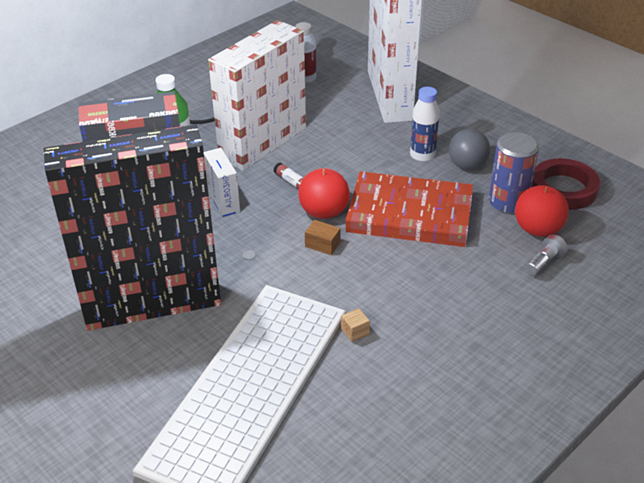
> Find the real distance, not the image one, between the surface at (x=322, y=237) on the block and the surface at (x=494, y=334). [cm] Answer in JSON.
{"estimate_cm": 30.3}
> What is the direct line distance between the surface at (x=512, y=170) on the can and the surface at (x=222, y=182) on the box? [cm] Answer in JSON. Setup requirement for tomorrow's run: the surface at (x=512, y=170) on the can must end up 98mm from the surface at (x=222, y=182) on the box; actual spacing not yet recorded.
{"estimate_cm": 46.3}
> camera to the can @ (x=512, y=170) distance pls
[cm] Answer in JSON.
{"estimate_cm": 142.7}
